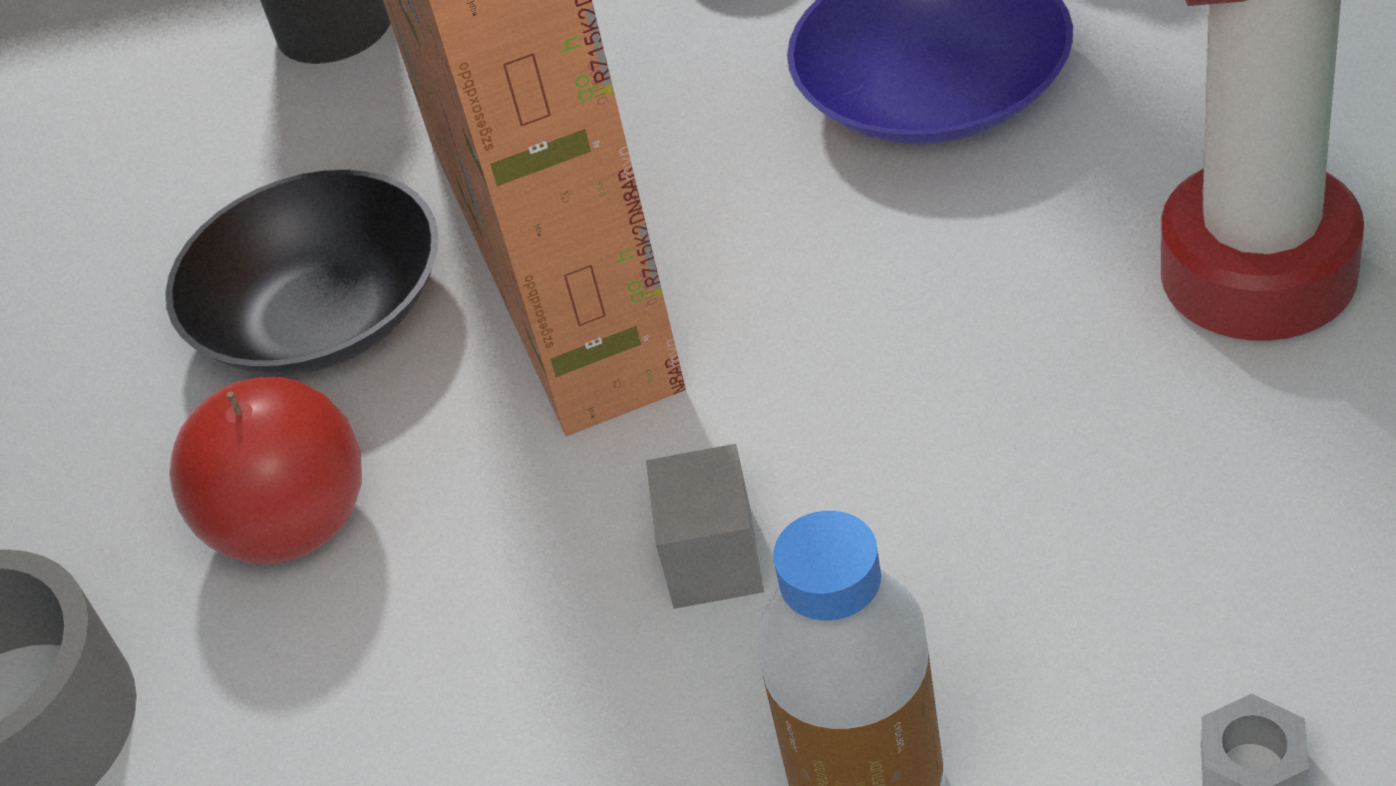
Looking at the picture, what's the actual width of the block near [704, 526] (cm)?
approximately 3 cm
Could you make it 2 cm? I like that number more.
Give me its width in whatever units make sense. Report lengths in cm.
approximately 3 cm
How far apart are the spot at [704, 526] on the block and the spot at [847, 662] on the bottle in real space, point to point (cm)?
approximately 14 cm
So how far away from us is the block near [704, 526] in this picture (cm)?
approximately 72 cm
